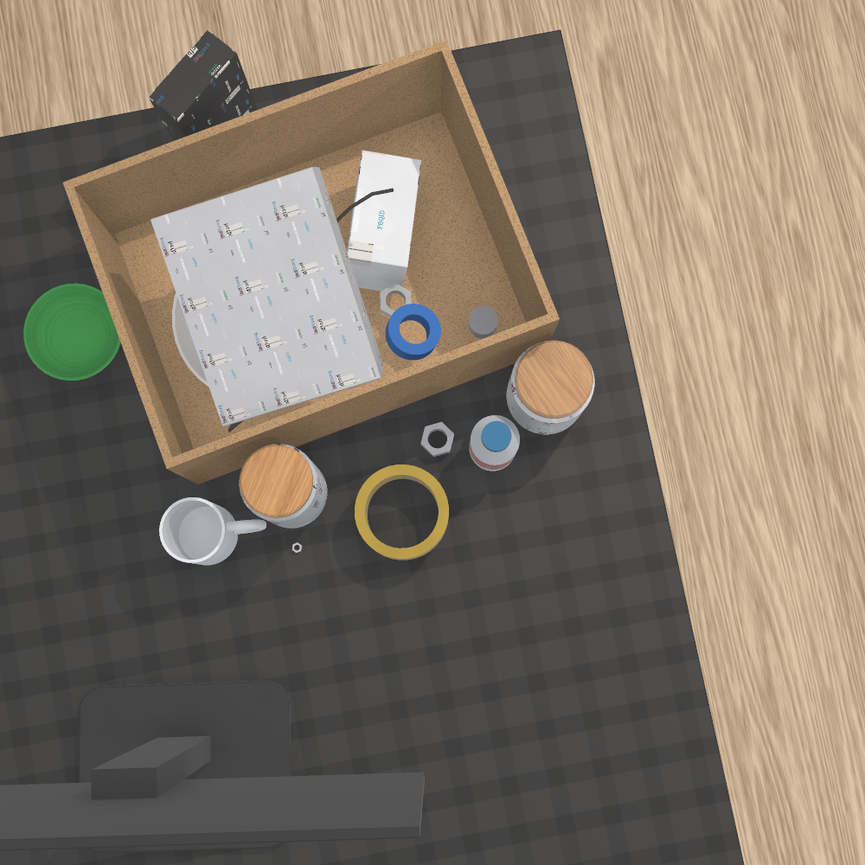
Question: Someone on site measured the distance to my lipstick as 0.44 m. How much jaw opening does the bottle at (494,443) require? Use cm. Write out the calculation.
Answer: Depth ≈ 137.2 cm
Edges: (472, 432), (515, 453)
Size in pixels = √((515 - 472)² + (453 - 432)²) = 48 px
Focal length ≈ 1360 px
Real size = depth × size in pixels / focal length = 137.2 × 48 / 1360 = 4.8 cm
